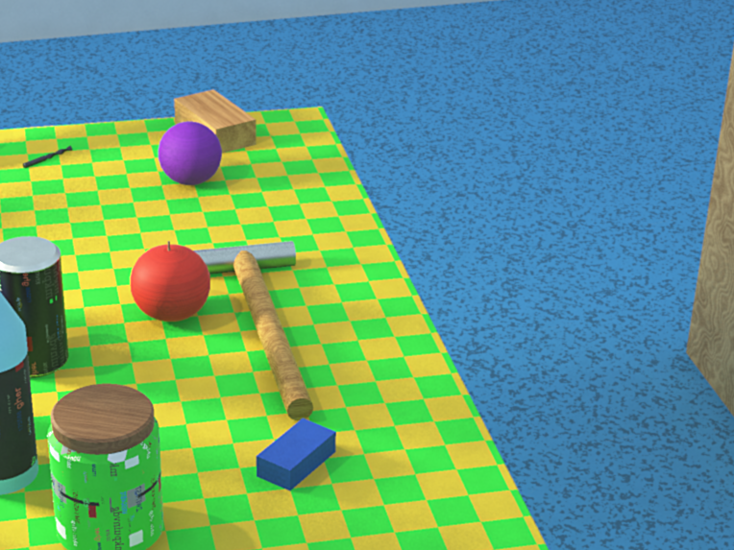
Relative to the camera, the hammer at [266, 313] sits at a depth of 1.6 m.
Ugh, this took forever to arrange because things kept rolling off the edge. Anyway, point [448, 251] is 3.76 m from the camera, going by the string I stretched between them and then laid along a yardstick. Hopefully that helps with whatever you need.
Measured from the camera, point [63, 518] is 1.4 m away.
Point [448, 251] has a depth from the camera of 3.76 m.
